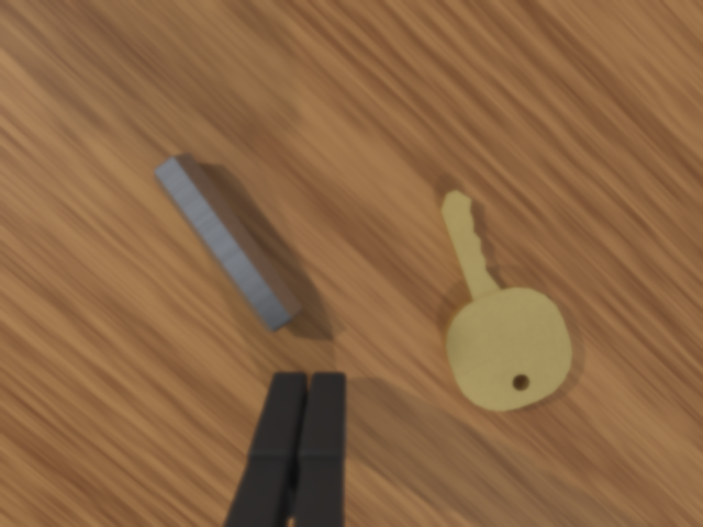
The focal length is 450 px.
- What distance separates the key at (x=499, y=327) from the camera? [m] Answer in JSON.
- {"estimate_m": 0.1}
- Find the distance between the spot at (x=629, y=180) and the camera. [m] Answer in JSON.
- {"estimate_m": 0.1}
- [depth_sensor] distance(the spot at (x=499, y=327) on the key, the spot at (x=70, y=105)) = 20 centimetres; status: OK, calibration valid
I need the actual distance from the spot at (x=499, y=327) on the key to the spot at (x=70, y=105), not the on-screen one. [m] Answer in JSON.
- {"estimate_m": 0.2}
